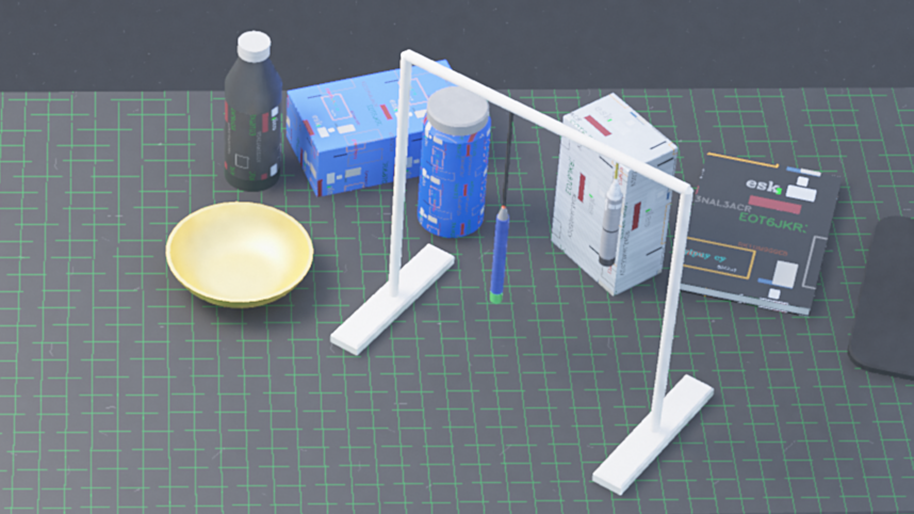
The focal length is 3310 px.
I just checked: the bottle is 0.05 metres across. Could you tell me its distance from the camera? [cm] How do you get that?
Physical span = 5.0 cm, as given
Edges: (225, 111), (280, 111)
Apparent span = 280 - 225 = 55 px
Depth = focal length * physical span / apparent span = 3310 * 5.0 / 55 = 300.9 cm
